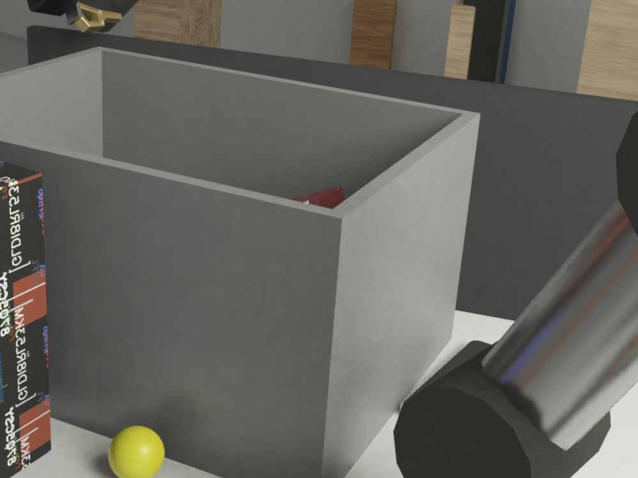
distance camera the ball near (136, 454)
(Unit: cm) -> 71.7 cm.
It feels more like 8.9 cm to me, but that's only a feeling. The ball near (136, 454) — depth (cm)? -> The ball near (136, 454) sits about 71.7 cm away.
